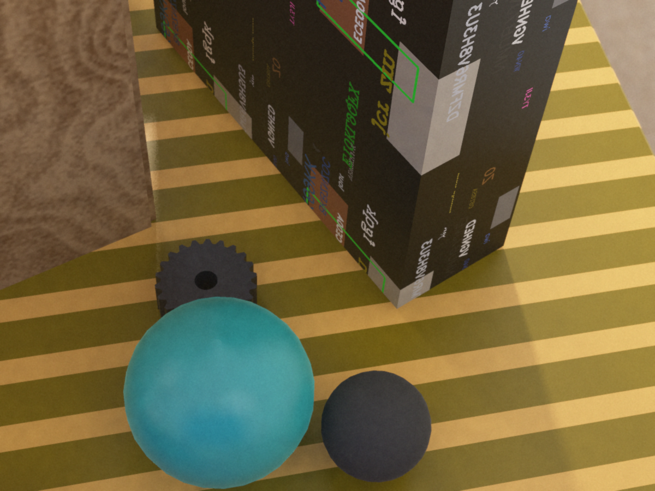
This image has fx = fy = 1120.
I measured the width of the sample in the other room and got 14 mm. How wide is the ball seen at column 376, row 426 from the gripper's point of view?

Close to 39 mm.

